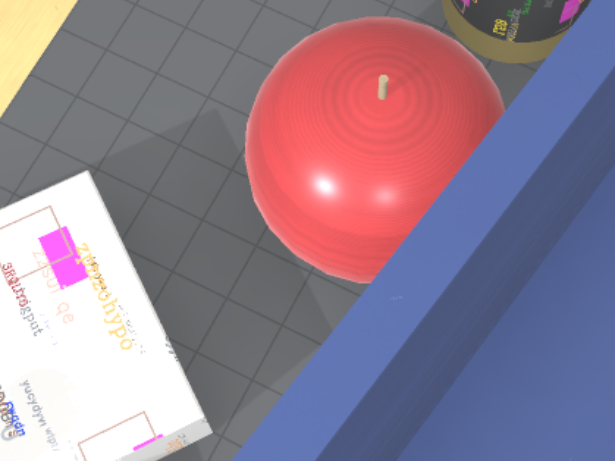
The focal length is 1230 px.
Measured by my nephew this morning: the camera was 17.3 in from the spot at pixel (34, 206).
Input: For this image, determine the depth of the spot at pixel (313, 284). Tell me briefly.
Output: 18.1 in from the camera.
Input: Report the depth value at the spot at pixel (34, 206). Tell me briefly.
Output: Based on your figure, 17.3 in.
